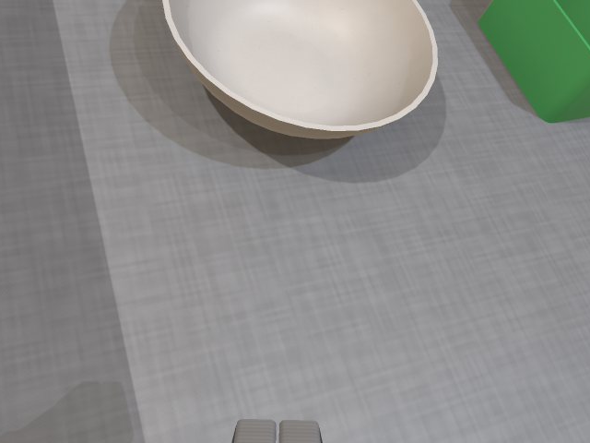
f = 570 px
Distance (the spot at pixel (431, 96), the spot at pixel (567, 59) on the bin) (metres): 0.085
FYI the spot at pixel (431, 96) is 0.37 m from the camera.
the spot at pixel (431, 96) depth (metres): 0.37
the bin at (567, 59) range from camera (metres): 0.362
